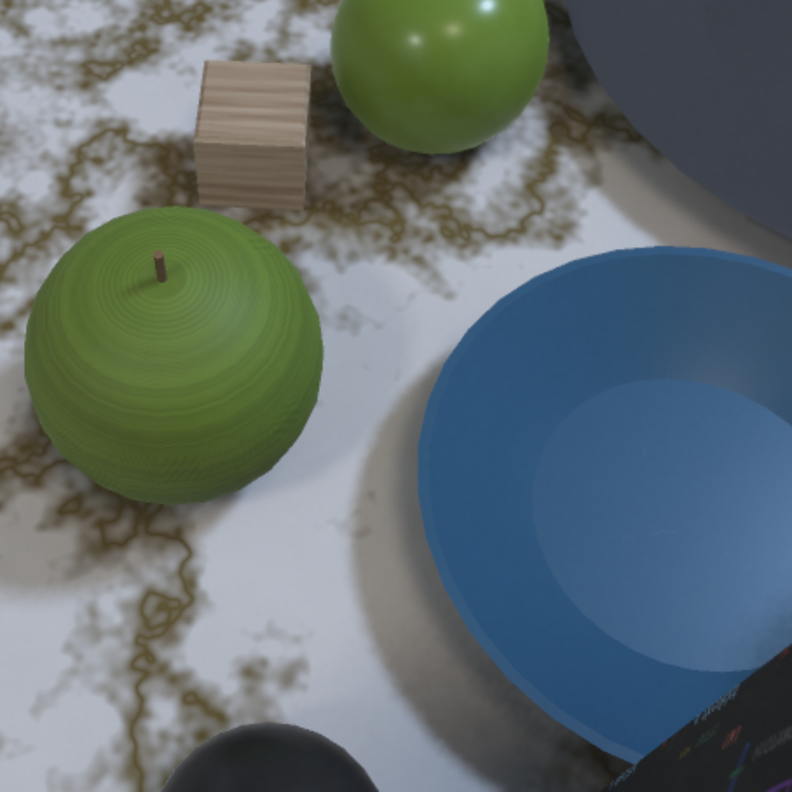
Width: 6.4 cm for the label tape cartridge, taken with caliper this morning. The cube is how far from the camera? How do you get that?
Physical size ≈ 3.5 cm
Edges: (196, 132), (307, 137)
Size in the image = √((307 − 196)² + (137 − 132)²) = 111 px
Focal length ≈ 1160 px
Depth = focal length × physical size ÷ size in the image = 1160 × 3.5 ÷ 111 = 36.6 cm
